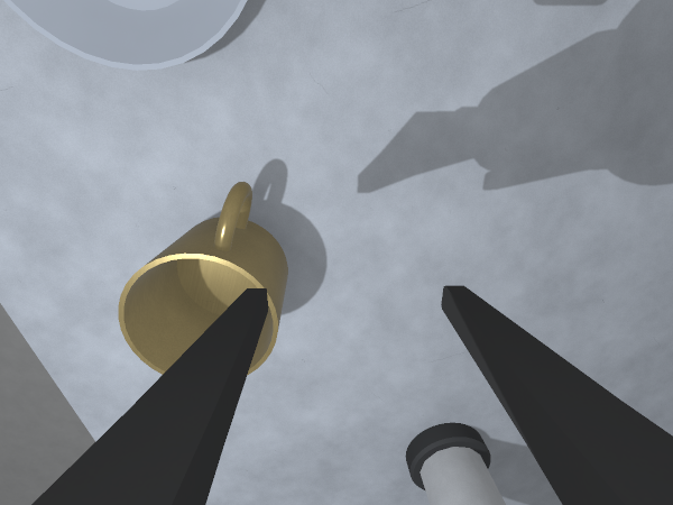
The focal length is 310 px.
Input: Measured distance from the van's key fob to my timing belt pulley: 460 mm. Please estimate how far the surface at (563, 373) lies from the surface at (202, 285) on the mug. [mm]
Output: 245 mm
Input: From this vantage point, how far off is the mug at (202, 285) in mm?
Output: 256 mm
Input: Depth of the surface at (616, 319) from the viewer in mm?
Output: 303 mm
